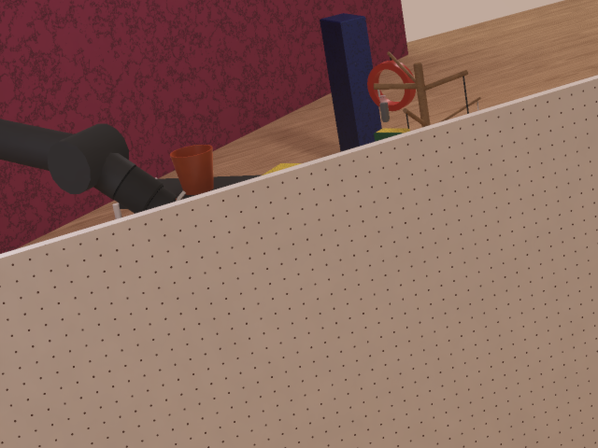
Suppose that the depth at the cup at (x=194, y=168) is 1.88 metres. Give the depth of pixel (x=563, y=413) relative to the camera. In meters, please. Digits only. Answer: 1.77
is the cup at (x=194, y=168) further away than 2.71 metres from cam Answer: No.
